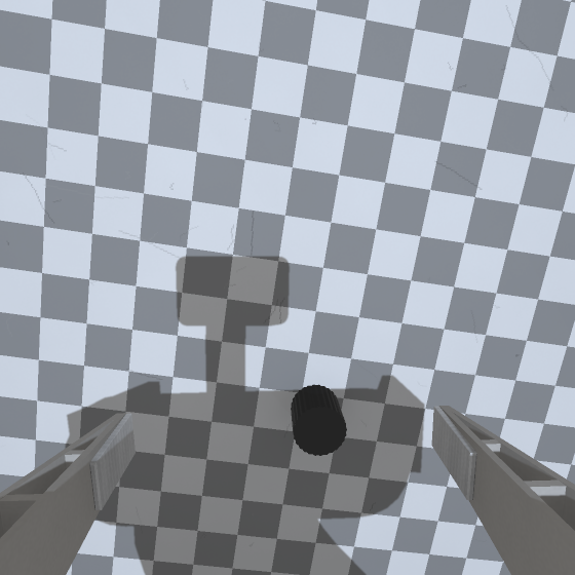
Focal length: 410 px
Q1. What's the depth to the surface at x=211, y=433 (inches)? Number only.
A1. 6.7

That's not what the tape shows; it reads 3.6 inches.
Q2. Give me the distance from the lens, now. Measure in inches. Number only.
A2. 3.6

